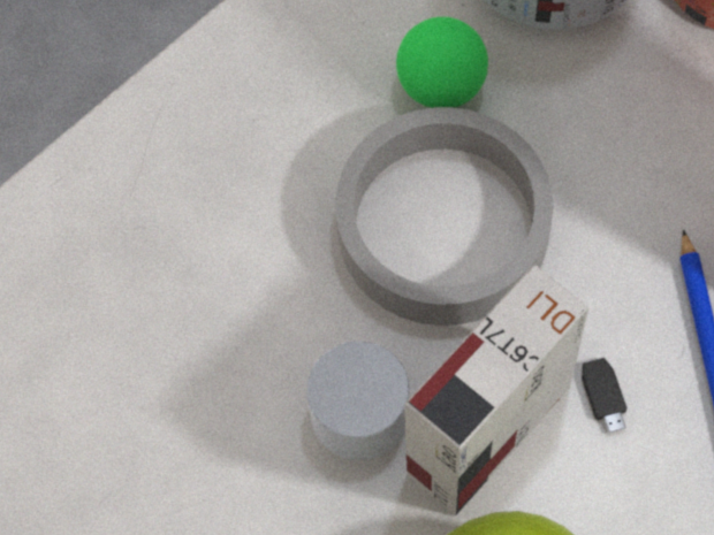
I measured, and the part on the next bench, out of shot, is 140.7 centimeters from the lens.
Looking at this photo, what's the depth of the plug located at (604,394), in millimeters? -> about 709 millimeters
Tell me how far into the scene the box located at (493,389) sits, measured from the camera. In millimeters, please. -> about 620 millimeters
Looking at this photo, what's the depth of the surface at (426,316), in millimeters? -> about 722 millimeters
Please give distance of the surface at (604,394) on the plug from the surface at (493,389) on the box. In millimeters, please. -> about 103 millimeters
